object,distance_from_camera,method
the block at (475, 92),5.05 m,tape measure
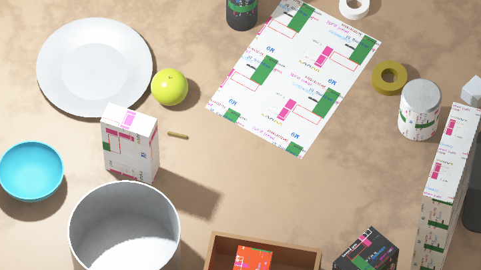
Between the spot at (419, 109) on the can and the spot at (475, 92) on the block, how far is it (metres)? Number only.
0.19

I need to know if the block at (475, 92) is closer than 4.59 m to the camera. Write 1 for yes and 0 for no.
0

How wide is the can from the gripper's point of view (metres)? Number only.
0.09

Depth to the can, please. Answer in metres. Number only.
4.93

